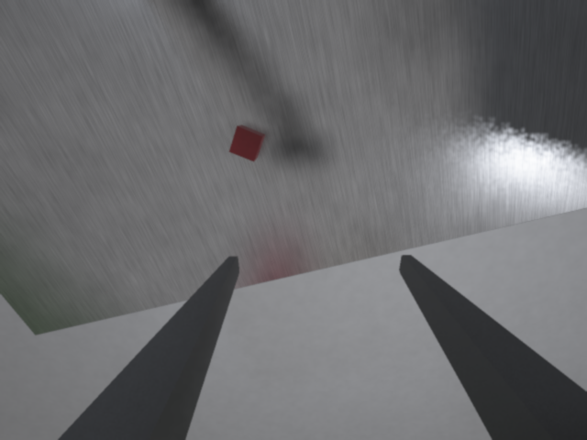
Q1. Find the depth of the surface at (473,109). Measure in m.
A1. 0.278 m

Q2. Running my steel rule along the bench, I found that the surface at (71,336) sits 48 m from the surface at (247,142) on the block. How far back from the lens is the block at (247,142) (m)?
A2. 0.265 m

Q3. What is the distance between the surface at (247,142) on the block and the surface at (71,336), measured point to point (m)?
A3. About 2 m, going by the photo. Is 48 m a typo?

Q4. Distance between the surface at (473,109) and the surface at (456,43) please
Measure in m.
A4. 0.067 m

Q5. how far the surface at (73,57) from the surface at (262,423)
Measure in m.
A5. 2.298 m

